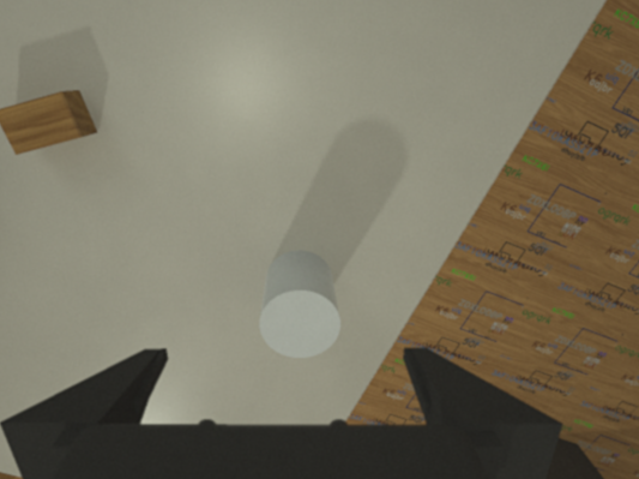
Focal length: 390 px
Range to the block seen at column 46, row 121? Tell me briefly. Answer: Looks like 18.7 cm.
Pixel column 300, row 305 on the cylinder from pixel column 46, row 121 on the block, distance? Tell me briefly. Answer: Around 15.9 cm, point to point.
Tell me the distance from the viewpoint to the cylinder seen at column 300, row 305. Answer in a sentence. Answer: I'd estimate 20.2 cm.
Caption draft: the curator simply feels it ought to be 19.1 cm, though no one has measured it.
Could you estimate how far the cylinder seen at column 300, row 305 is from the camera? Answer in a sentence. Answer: It's 20.2 cm away.
